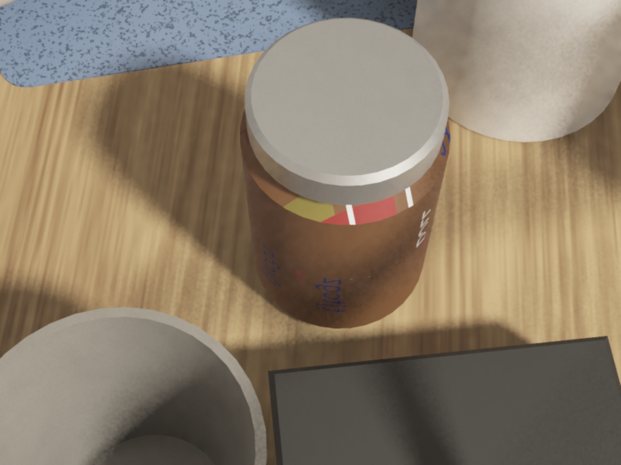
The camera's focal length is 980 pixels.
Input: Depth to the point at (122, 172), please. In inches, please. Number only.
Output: 15.5
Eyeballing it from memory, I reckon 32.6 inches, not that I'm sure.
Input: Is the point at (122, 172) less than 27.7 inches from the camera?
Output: Yes.
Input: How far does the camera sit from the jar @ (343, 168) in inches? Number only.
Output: 10.6
